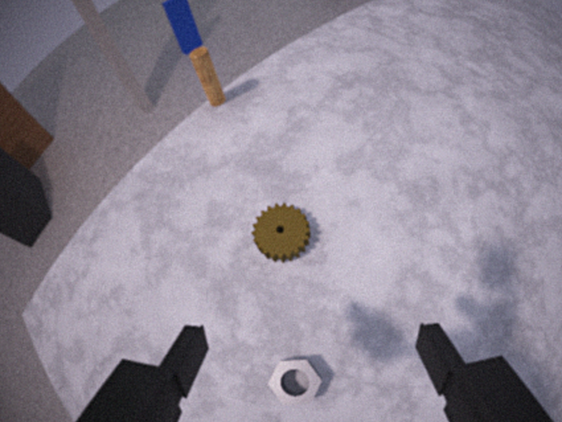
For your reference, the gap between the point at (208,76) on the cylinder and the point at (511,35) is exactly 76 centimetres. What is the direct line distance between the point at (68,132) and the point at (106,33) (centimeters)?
approx. 111.3 cm
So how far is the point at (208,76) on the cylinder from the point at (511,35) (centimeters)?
76 cm
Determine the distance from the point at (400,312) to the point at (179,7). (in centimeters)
approx. 223.8 cm
